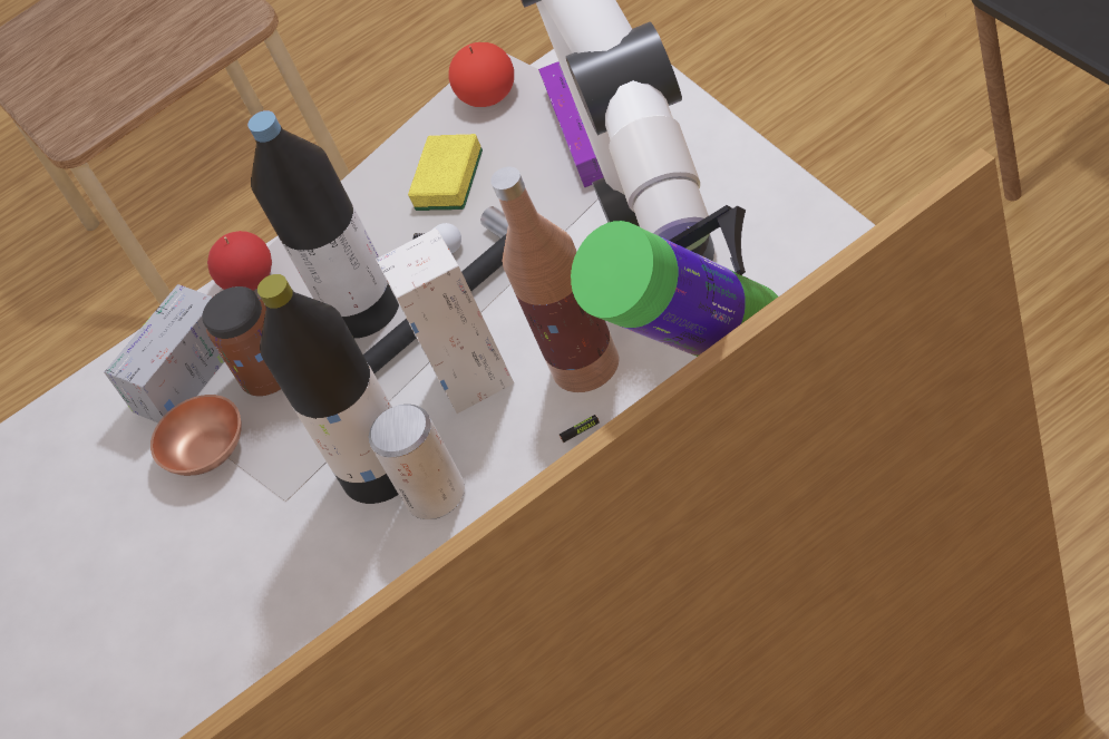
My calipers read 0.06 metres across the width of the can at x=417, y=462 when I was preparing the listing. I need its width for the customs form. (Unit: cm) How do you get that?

Real size ≈ 6.0 cm (as stated)
No estimate is needed, so the answer is 6.0 cm.
